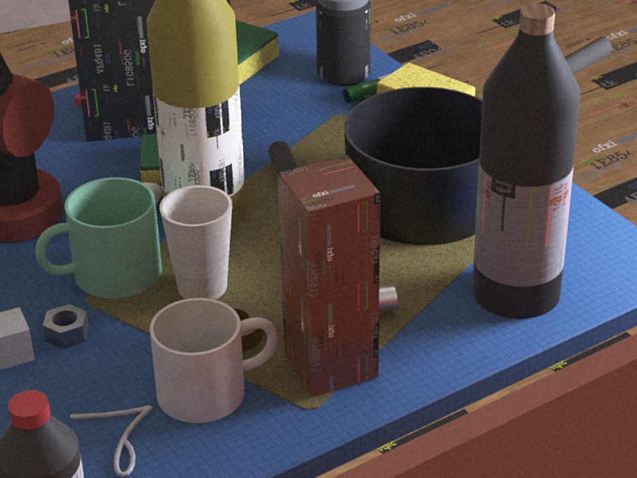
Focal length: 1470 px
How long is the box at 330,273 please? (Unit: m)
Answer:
Around 0.22m long.
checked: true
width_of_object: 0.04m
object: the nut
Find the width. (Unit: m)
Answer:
Based on your figure, 0.04m.
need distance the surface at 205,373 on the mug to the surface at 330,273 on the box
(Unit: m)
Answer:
It comes to 0.13m.
